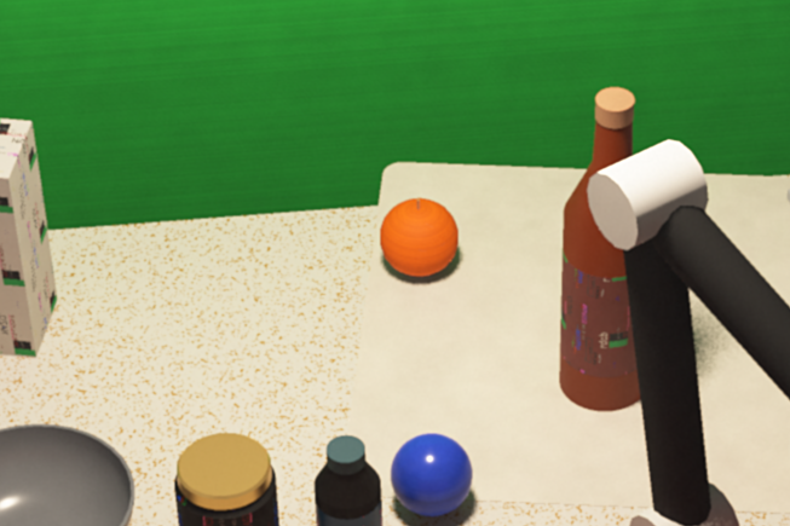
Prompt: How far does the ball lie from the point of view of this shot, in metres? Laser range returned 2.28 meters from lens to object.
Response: 2.28

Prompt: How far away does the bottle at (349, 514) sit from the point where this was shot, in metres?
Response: 2.21

